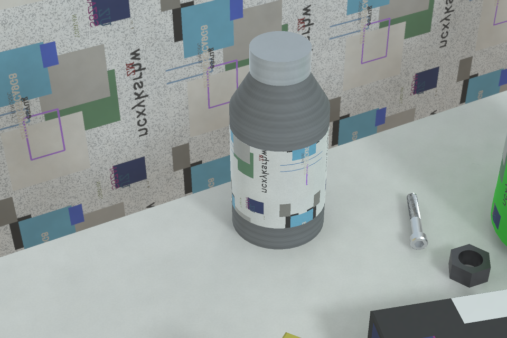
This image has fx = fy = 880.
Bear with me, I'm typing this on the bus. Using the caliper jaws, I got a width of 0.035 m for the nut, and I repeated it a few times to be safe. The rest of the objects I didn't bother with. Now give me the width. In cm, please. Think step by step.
Real span = 3.5 cm (your figure)
There's nothing to calculate: the width is 3.5 cm.
